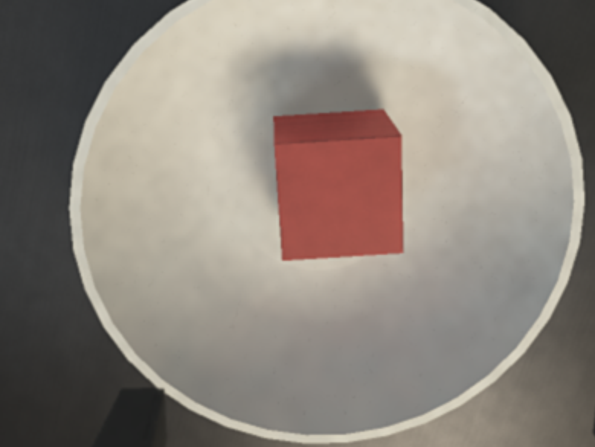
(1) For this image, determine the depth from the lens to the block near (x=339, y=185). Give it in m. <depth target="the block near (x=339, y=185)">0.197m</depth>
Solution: That's 0.197m.
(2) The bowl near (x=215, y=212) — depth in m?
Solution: It's 0.233m away.
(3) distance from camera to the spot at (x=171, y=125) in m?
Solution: 0.214m from the camera.
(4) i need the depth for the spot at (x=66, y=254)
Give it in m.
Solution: 0.24m.
